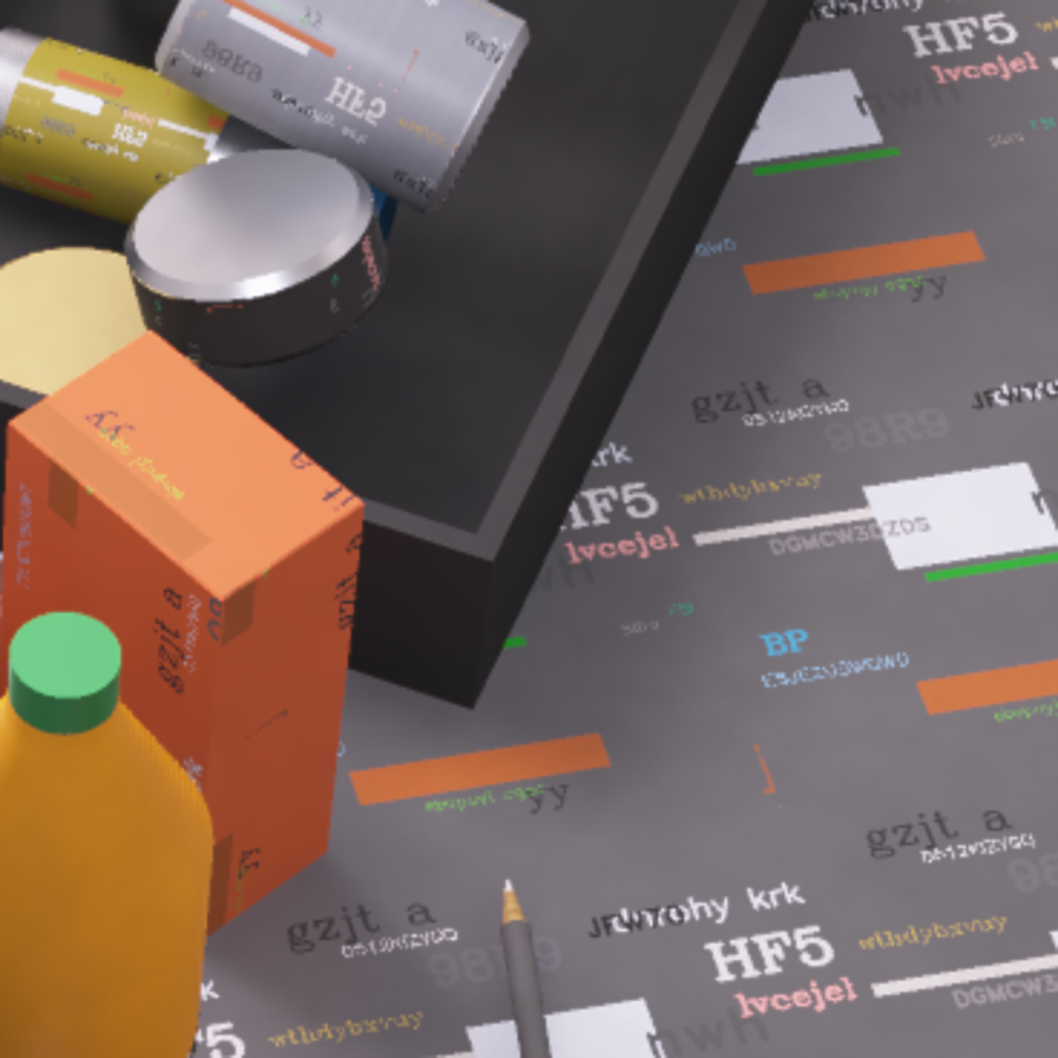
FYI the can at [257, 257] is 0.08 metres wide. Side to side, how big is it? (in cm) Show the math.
Physical size = 8.0 cm (from the question)
There's nothing to calculate: the width is 8.0 cm.
